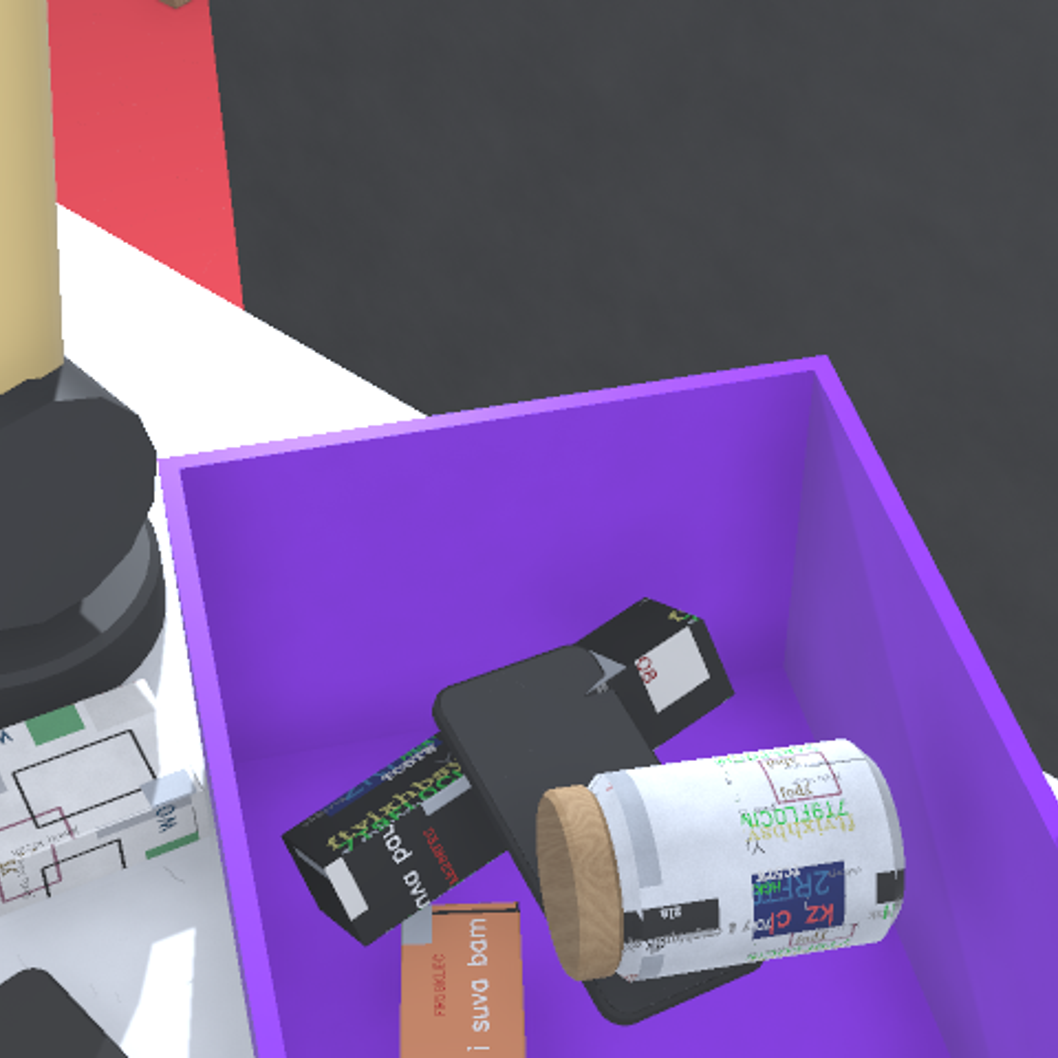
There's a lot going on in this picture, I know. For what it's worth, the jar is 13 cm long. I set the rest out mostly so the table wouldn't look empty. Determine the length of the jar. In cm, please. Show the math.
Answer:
Real size ~ 13.0 cm, as given
There's nothing to calculate: the length is 13.0 cm.
